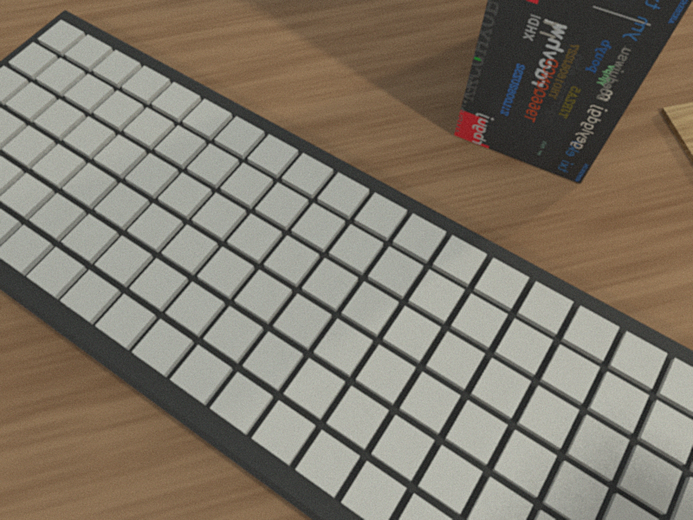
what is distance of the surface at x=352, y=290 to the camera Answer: 0.24m
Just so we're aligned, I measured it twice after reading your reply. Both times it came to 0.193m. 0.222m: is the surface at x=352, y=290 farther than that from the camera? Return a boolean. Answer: false
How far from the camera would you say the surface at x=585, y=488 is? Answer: 0.163m
